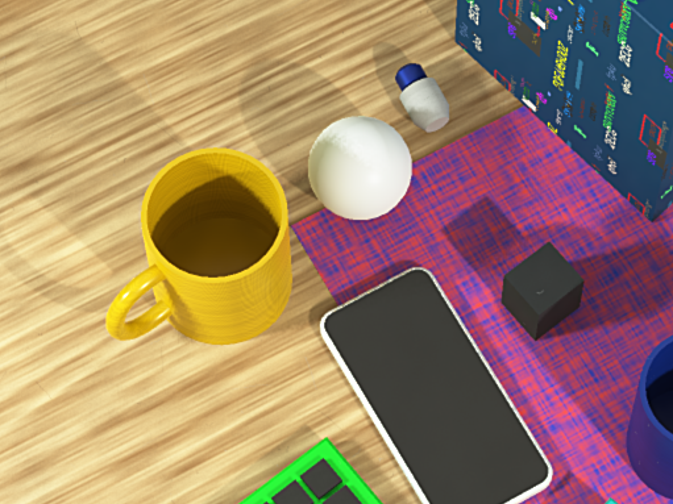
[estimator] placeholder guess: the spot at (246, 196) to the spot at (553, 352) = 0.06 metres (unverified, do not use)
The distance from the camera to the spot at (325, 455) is 1.62 metres.
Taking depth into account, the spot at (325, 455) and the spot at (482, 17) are 0.25 metres apart.
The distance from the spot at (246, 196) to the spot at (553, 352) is 0.19 metres.
